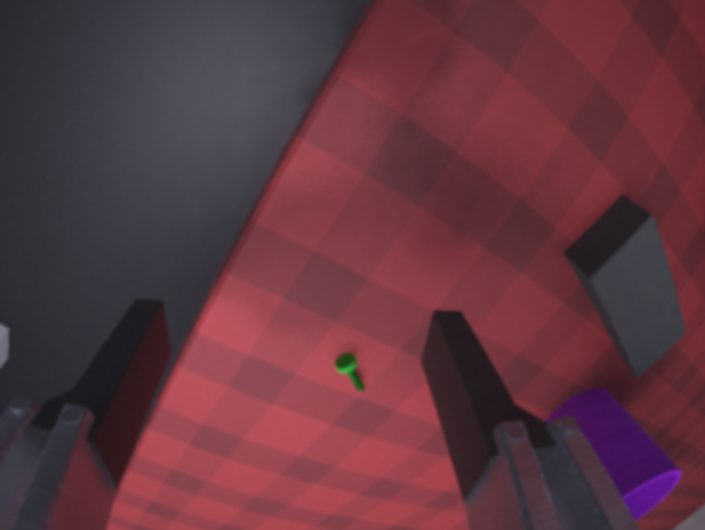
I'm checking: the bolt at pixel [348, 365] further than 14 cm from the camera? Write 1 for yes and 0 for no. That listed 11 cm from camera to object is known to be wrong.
1

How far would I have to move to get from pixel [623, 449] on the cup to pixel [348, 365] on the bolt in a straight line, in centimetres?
About 16 cm.

